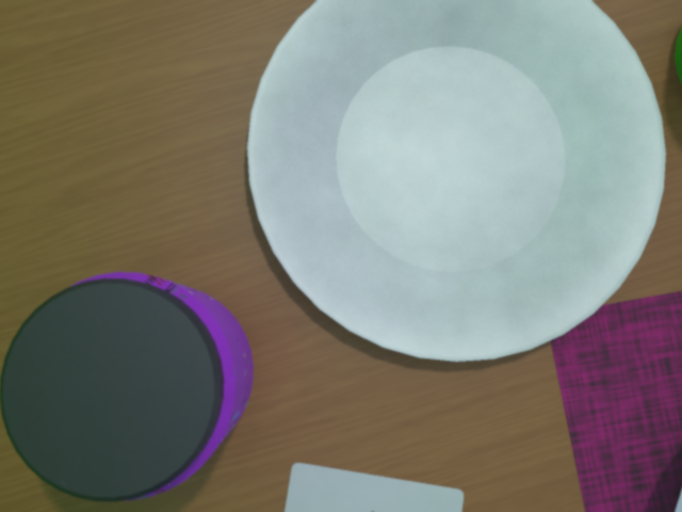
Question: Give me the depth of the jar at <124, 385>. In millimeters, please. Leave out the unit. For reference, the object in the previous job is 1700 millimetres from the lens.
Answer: 276

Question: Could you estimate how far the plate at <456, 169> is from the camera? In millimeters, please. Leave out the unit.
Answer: 403

